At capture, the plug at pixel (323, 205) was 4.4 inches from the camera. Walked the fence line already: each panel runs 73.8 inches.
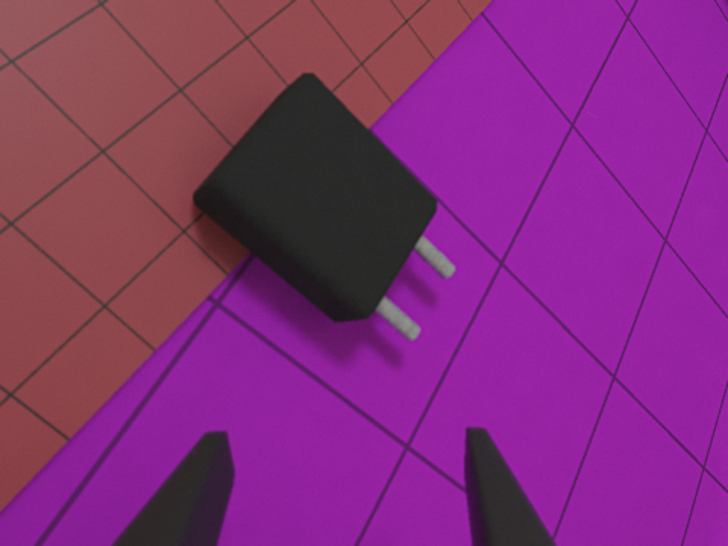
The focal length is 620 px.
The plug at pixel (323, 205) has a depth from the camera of 4.4 inches.
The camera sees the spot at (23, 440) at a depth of 3.8 inches.
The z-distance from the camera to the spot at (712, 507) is 7.5 inches.
